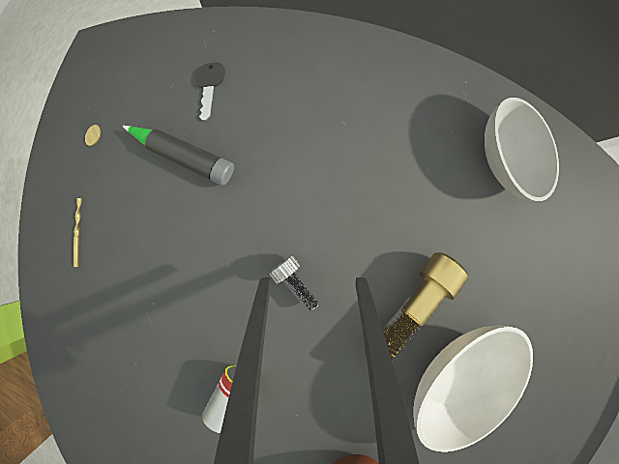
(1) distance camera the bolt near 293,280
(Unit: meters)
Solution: about 0.161m
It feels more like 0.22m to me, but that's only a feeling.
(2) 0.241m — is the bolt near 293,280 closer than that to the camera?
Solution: yes
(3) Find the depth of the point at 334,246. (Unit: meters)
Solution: about 0.175m
